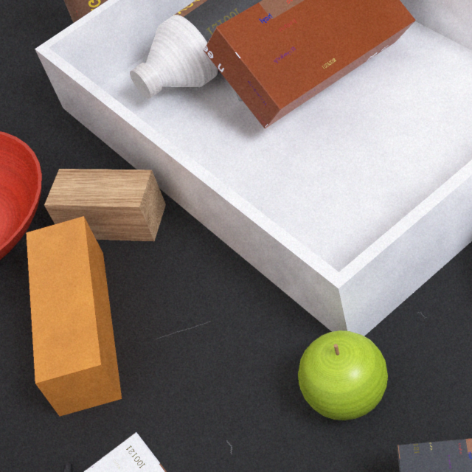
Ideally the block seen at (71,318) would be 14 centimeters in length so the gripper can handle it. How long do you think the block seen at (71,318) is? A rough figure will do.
About 15 centimeters, I think.
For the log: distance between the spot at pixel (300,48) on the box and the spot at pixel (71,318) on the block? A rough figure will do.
It comes to 30 centimeters.
